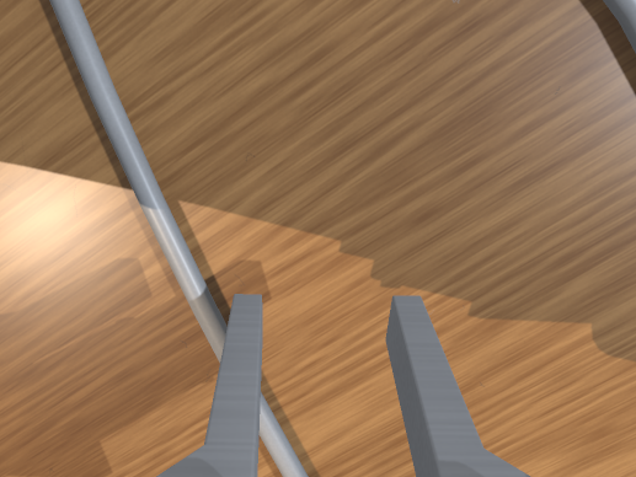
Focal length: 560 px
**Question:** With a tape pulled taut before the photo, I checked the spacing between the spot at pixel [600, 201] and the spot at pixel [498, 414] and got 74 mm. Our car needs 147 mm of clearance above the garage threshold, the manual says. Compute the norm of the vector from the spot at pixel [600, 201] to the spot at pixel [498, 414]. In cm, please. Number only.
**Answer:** 7.4

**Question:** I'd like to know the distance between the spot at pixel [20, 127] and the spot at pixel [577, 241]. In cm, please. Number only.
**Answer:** 17

